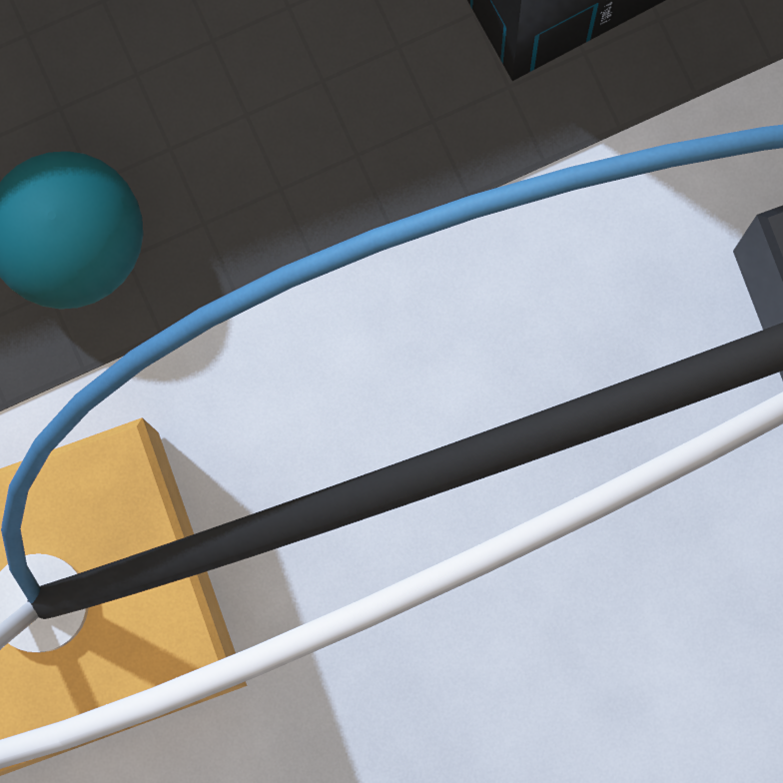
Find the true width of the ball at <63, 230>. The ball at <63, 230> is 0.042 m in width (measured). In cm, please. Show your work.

Real span = 4.2 cm (your figure)
There's nothing to calculate: the width is 4.2 cm.
